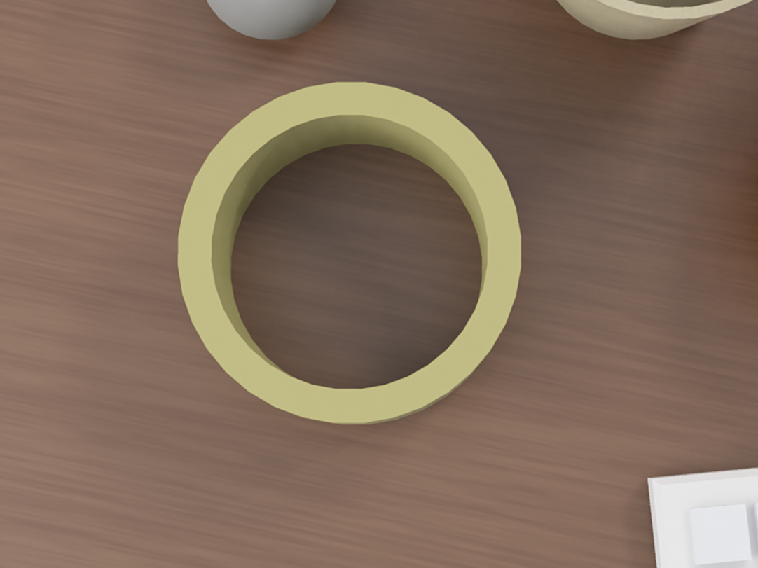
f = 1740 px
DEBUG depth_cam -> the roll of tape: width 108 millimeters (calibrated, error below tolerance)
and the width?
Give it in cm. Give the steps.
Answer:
Real size ~ 10.8 cm (from the question)
So the width is 10.8 cm.
